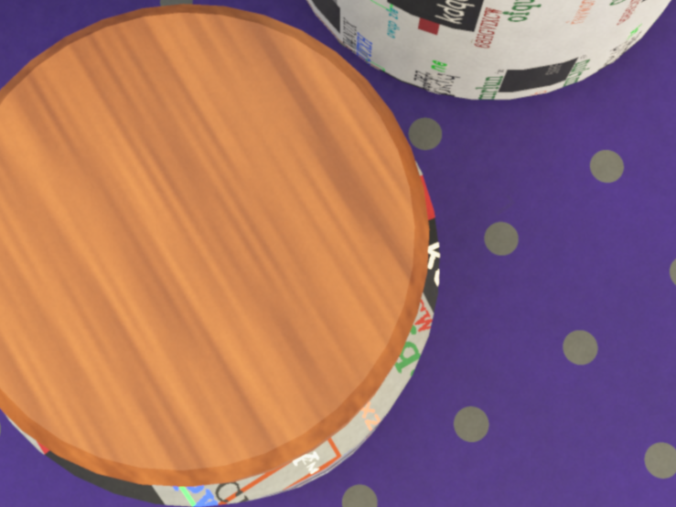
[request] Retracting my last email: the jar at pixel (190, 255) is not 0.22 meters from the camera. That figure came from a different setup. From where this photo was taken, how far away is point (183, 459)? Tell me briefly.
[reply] Roughly 0.16 meters from the viewpoint.
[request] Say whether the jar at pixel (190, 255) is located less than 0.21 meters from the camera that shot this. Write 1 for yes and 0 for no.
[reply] 1
